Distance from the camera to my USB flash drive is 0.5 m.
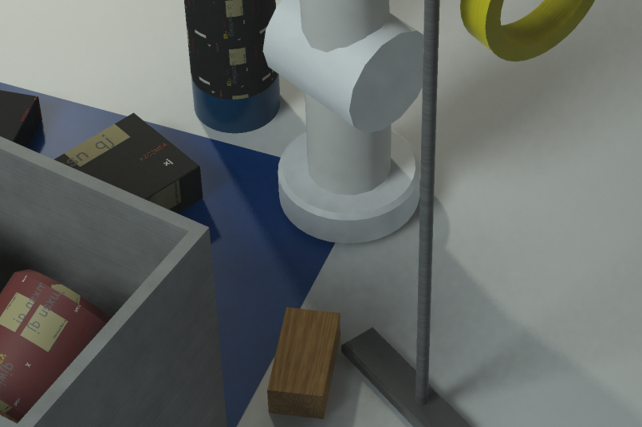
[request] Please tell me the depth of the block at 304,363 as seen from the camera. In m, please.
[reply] 1.4 m
